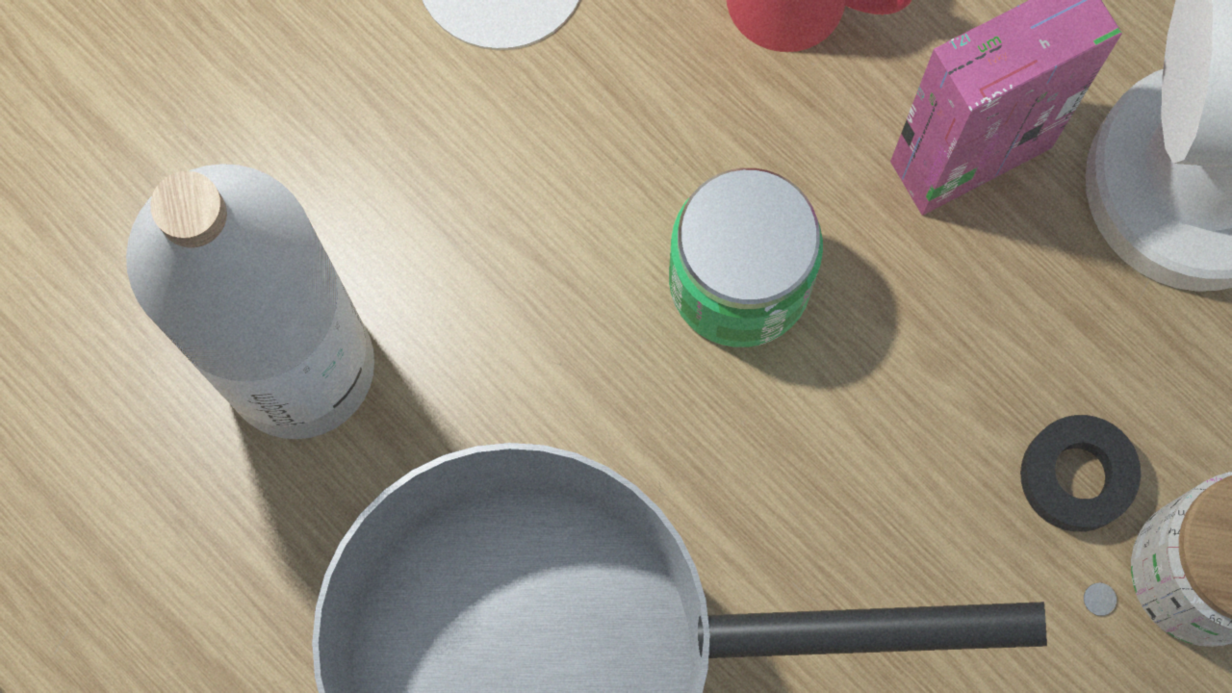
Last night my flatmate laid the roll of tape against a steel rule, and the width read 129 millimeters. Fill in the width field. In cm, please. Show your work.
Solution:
Real span = 12.9 cm (as stated)
No estimate is needed, so the answer is 12.9 cm.
